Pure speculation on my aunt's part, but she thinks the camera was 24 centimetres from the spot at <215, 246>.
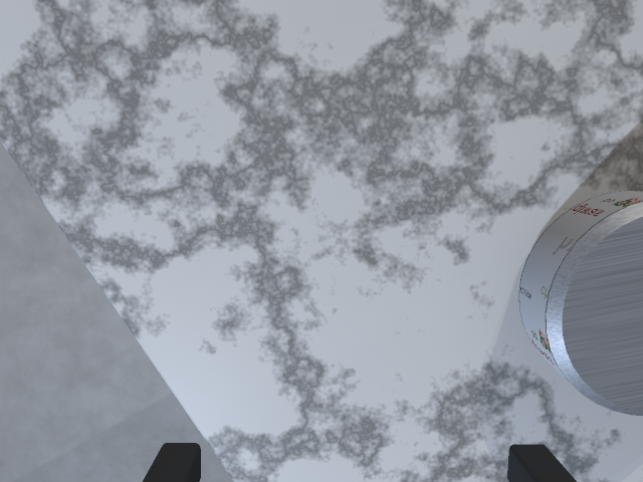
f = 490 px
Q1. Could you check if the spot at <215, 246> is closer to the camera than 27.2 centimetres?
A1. Yes.

